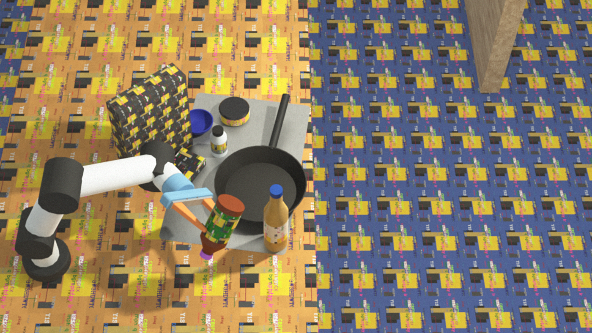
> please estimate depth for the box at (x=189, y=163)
8.1 feet
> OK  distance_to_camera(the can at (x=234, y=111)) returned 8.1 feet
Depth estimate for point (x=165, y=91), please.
7.3 feet
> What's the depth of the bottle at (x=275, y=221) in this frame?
7.1 feet
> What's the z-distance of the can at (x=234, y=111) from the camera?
8.1 feet
